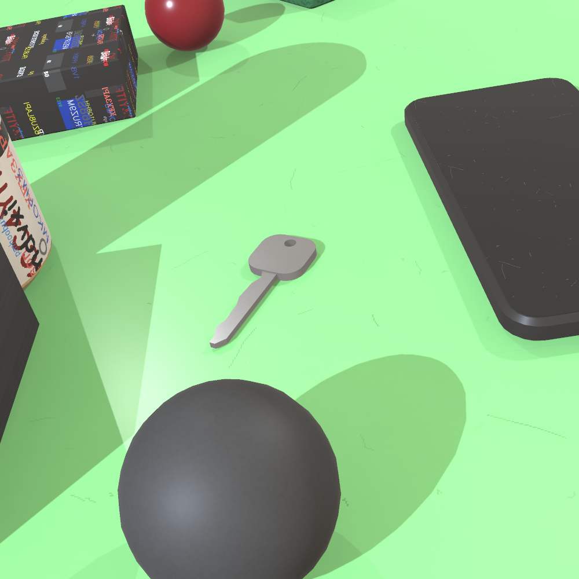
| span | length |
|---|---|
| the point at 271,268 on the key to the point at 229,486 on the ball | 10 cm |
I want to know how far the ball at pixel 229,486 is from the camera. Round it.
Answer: About 10 cm.
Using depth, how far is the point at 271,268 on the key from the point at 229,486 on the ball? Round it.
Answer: 10 cm.
